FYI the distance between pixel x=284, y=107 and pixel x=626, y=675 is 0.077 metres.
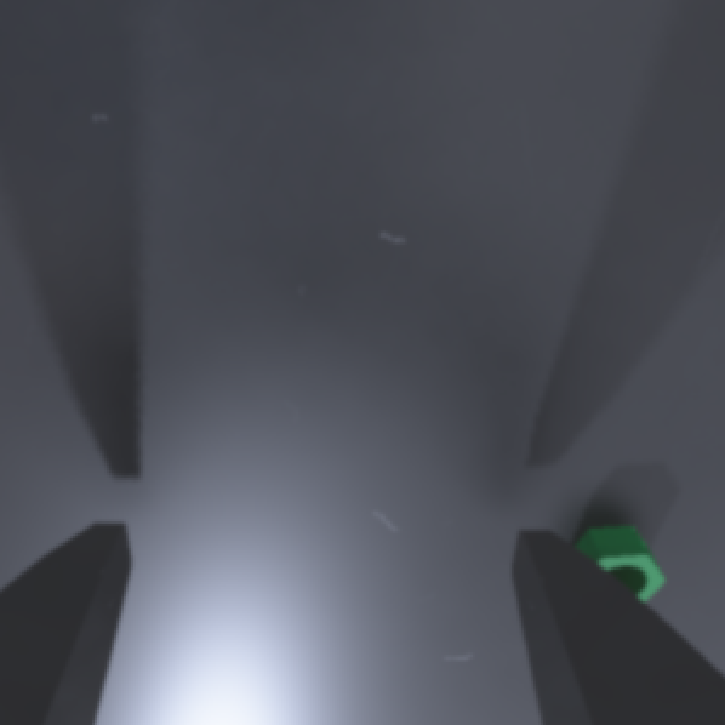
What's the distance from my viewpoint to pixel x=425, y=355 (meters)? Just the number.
0.107

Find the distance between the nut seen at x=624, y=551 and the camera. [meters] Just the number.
0.122

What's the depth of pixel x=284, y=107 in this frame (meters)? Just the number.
0.086

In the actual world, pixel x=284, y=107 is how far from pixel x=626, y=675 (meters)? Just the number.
0.077

